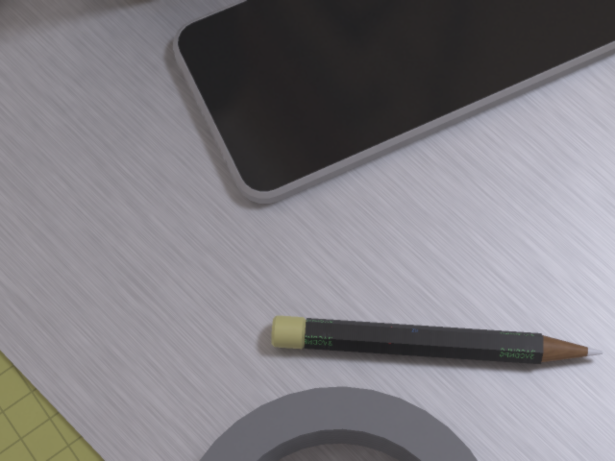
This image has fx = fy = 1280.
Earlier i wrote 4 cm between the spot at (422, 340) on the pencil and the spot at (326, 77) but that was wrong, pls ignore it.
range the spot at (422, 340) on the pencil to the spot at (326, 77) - 10.3 cm
